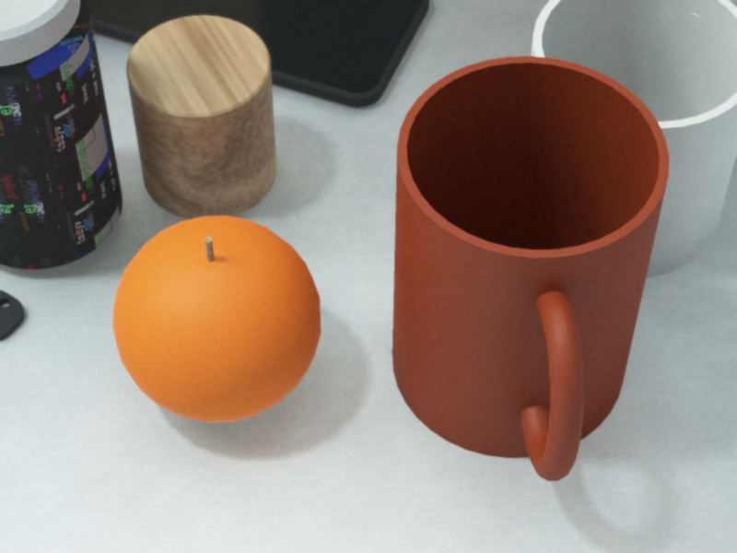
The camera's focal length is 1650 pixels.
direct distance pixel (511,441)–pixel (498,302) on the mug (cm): 8
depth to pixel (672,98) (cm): 64
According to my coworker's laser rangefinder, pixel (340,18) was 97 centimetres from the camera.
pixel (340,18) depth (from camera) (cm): 97
